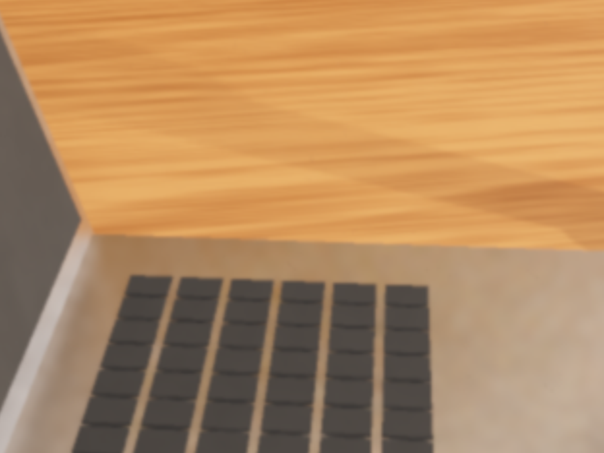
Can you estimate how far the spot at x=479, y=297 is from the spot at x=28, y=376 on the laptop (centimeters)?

17.1 cm

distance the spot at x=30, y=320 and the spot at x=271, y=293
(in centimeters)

9.6 cm

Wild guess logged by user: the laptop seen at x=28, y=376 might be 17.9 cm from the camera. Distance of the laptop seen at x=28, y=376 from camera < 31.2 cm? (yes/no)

no

